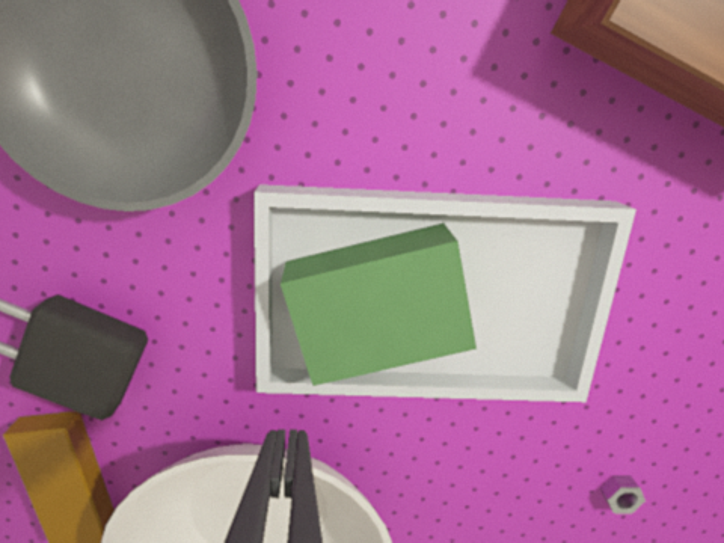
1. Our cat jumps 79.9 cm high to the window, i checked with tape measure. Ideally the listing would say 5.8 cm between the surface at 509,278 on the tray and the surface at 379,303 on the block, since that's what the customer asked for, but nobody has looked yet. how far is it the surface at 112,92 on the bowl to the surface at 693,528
34.1 cm
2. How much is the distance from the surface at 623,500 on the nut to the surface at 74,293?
27.5 cm
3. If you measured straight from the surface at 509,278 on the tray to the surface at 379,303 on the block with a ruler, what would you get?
6.1 cm
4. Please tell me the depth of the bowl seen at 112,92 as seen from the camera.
17.6 cm
